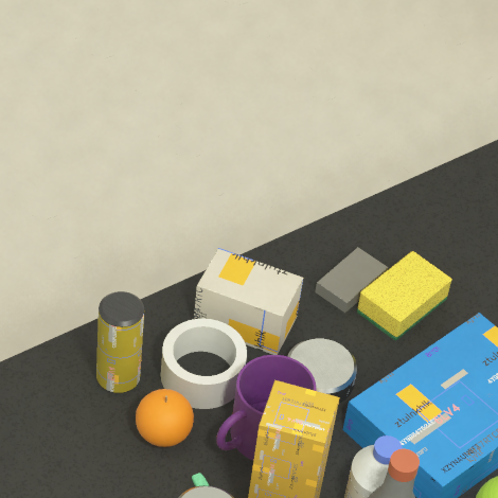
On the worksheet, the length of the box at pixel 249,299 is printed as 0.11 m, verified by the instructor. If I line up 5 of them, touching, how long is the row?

0.55 m

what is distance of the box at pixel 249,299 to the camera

roughly 2.03 m

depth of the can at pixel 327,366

roughly 2.03 m

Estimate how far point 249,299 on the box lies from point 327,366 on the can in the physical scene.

roughly 0.11 m

